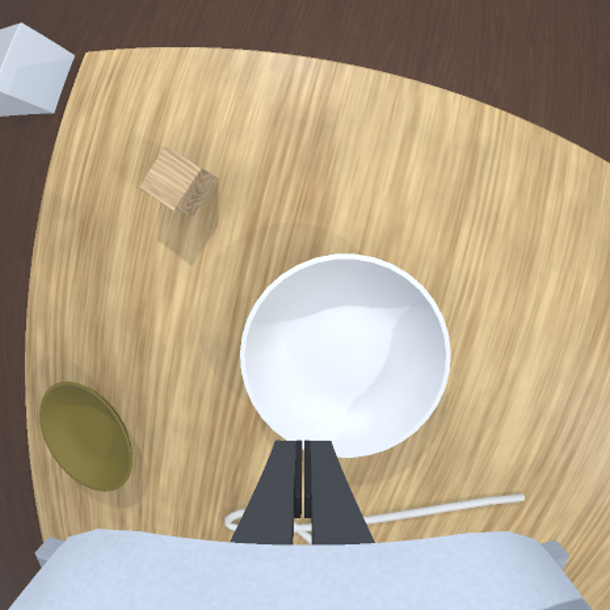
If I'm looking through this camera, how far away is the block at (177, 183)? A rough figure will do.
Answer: Approximately 21 centimetres.
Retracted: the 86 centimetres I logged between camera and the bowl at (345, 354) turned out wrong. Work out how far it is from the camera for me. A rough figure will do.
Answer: Approximately 24 centimetres.
